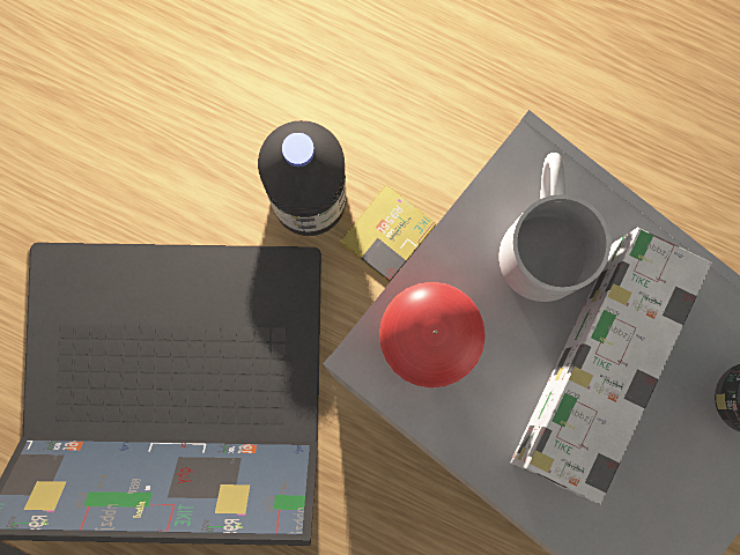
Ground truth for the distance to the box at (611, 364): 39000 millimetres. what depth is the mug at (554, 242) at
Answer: around 1003 millimetres
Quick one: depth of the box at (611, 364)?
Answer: Roughly 906 millimetres. The 39000 millimetres figure must have the wrong number or unit.
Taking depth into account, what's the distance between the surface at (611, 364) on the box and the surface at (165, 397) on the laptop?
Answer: around 743 millimetres
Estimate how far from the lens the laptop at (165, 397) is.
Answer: around 1527 millimetres
